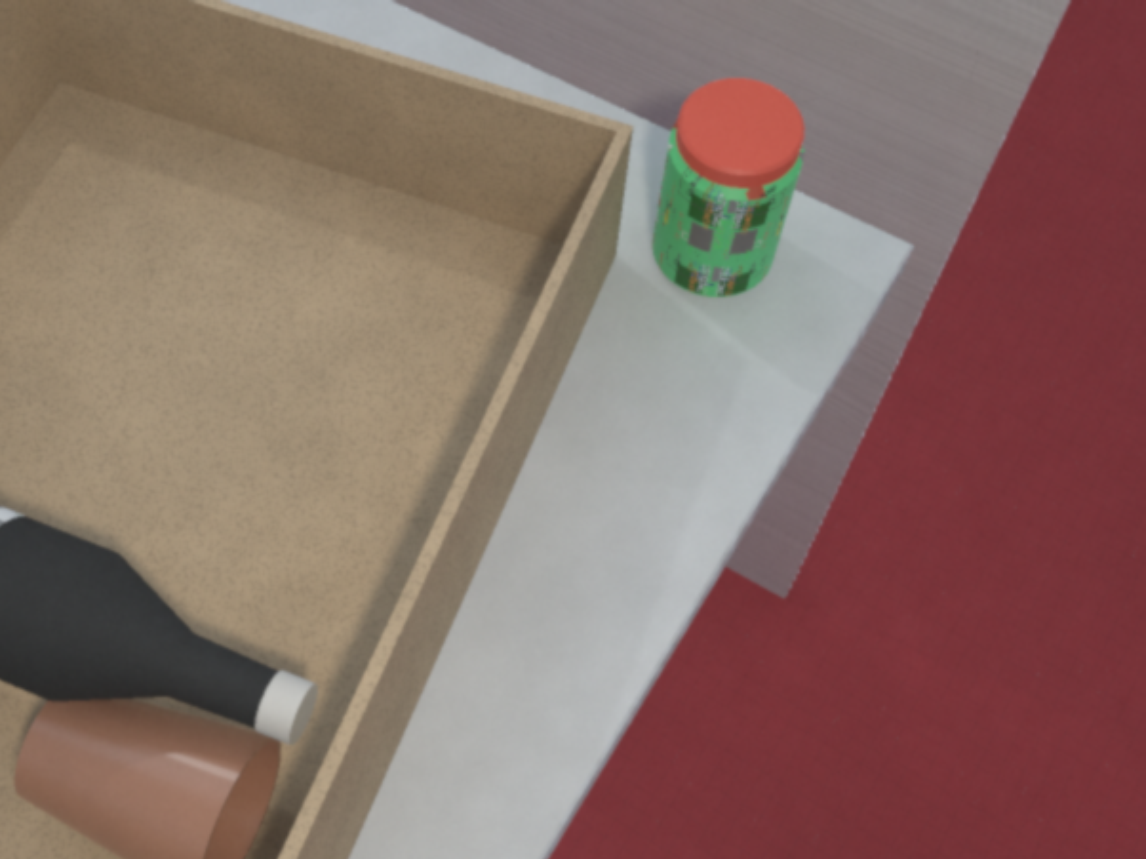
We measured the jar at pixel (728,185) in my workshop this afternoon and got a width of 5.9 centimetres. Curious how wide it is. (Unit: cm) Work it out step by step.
Actual size = 5.9 cm (given)
There's nothing to calculate: the width is 5.9 cm.
